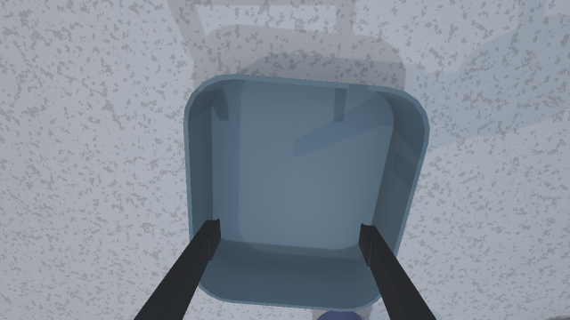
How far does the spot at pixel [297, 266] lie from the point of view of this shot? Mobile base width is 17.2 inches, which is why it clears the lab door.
~11.3 inches

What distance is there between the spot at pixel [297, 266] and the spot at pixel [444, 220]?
~6.8 inches

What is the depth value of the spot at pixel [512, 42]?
~8.4 inches

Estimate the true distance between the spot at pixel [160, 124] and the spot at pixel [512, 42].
~13.1 inches

